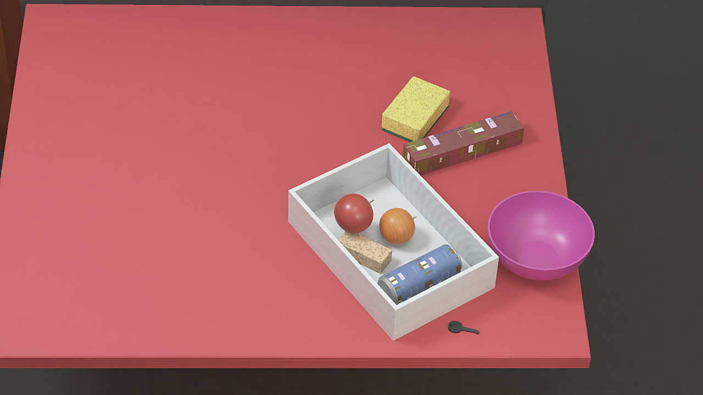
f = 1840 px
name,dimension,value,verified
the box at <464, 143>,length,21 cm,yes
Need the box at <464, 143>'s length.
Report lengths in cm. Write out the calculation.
Real span ≈ 21.0 cm (your figure)
Answer: 21.0 cm
